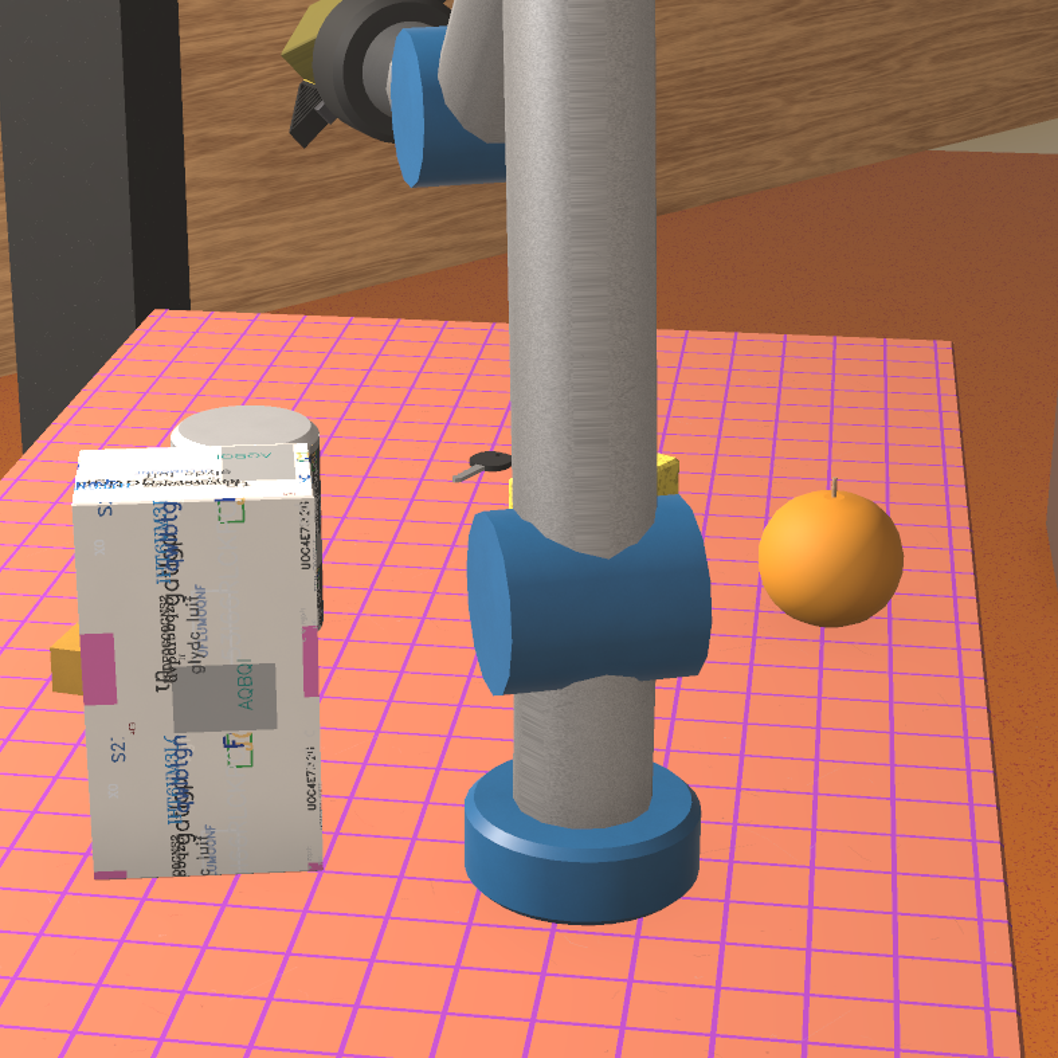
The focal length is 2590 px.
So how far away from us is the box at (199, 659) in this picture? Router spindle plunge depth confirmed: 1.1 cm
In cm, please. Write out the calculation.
Real span ≈ 17.9 cm
Opposite edges: (190, 447), (208, 875)
Span in the image = sqrt((208 - 190)^2 + (875 - 447)^2) = 428 px
Distance = focal length * real span / span in the image = 2590 * 17.9 / 428 = 108.3 cm
